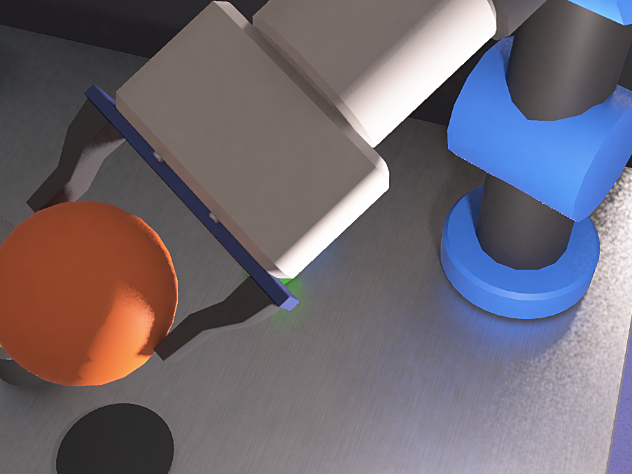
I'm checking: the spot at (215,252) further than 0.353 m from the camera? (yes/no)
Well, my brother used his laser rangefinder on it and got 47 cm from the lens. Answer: yes
